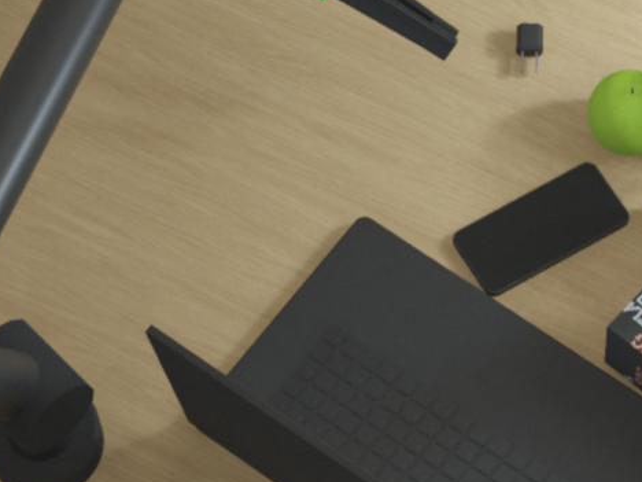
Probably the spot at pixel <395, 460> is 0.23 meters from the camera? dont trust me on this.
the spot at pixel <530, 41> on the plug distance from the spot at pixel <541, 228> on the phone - 0.18 meters
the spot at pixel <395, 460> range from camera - 2.56 meters
